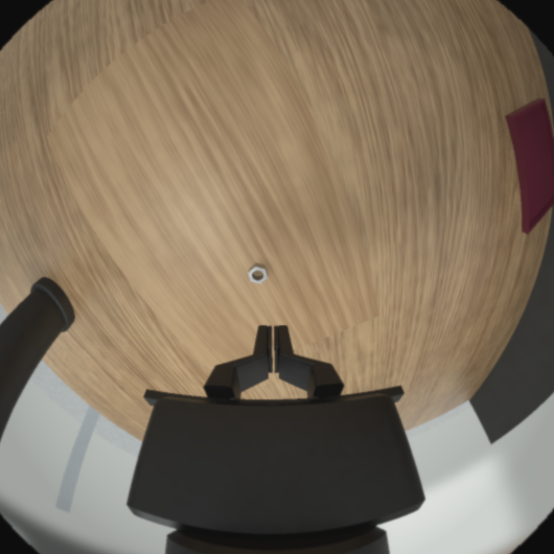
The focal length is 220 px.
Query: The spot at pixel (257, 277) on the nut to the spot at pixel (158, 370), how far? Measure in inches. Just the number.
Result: 9.1
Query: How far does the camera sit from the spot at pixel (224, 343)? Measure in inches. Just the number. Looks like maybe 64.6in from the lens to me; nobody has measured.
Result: 10.2
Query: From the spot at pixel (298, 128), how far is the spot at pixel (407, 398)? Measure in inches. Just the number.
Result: 21.1
